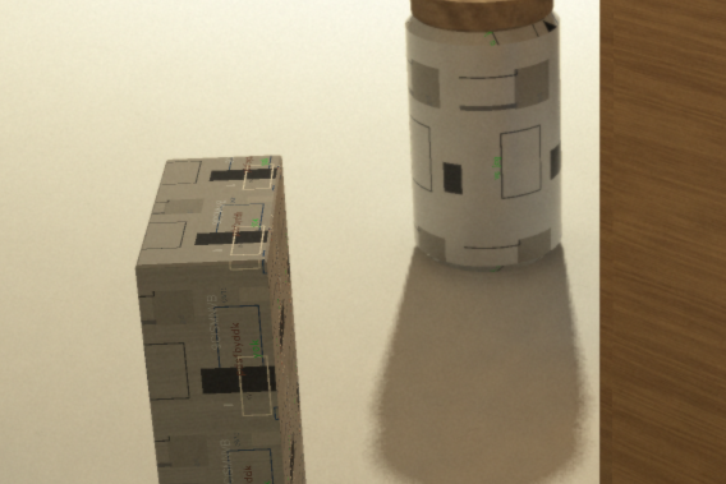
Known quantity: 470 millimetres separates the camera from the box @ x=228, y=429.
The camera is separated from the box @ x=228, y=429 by 470 millimetres.
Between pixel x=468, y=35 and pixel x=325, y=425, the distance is 166 millimetres.
